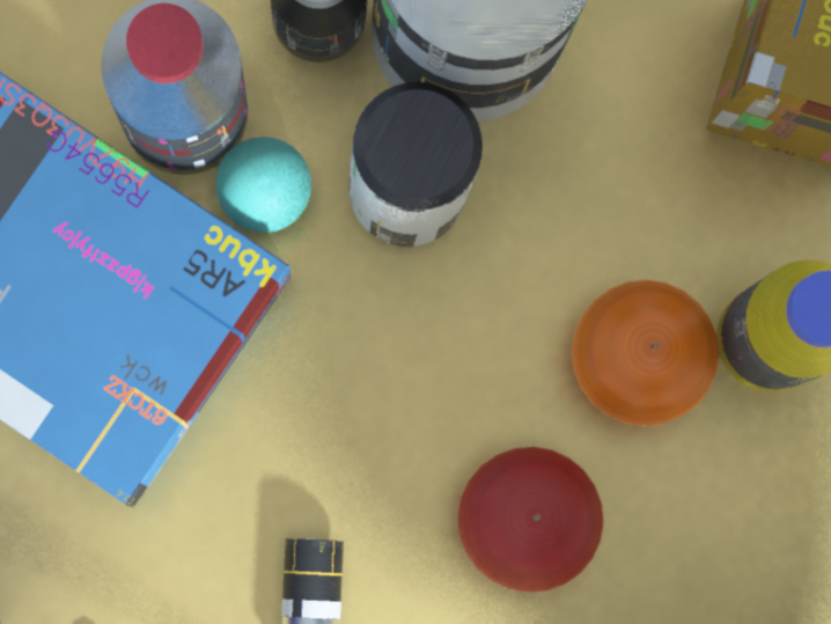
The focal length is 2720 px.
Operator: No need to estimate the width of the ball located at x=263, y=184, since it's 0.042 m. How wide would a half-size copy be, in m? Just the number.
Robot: 0.021
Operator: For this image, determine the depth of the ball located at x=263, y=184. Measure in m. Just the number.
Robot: 1.192
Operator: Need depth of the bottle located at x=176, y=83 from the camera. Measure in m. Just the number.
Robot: 1.089
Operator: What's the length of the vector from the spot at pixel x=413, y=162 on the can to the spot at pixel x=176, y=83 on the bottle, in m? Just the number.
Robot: 0.101
